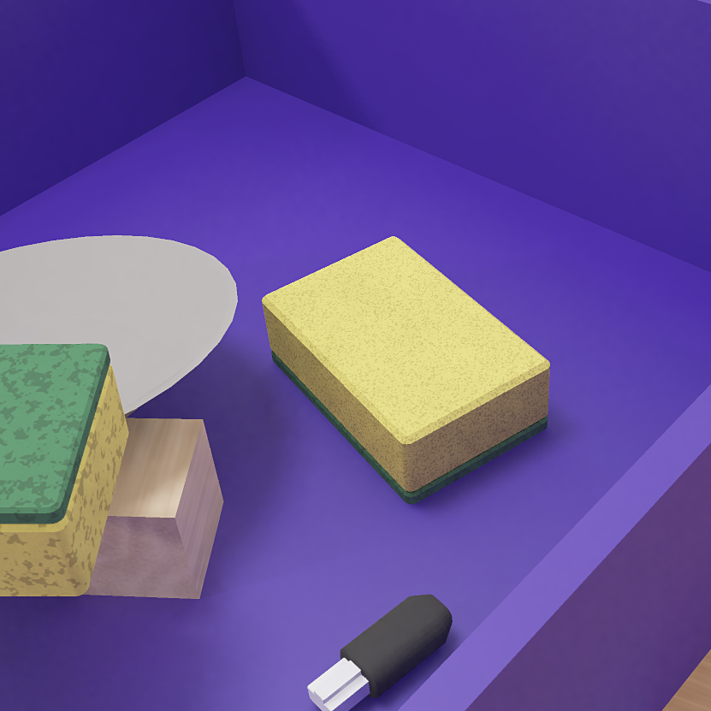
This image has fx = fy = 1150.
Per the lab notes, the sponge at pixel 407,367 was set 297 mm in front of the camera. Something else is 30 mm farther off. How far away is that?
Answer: That would be 327 mm.
